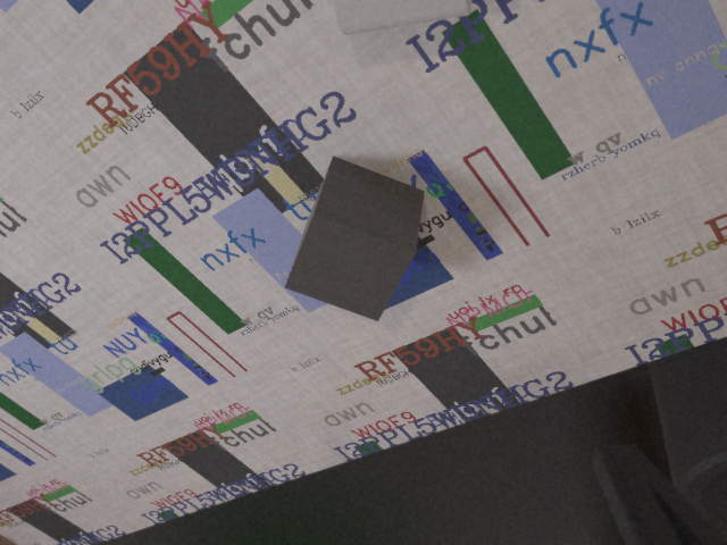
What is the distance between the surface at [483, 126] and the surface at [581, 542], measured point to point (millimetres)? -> about 2114mm
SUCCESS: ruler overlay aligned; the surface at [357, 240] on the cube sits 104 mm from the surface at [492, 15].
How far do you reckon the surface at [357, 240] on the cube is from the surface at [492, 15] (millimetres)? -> 104mm
